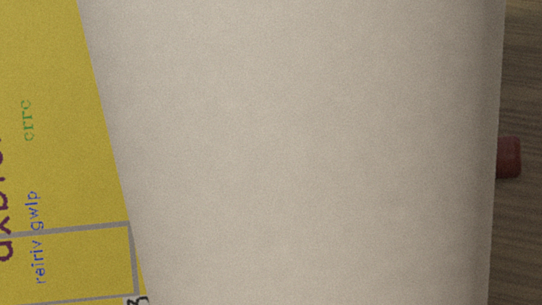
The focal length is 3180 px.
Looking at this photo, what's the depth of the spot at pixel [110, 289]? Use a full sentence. The camera is separated from the spot at pixel [110, 289] by 622mm.
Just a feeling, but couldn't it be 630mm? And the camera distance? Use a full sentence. The depth of the spot at pixel [110, 289] is 622mm.
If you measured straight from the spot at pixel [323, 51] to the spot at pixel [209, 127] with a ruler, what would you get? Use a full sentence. From the spot at pixel [323, 51] to the spot at pixel [209, 127] it is 24mm.
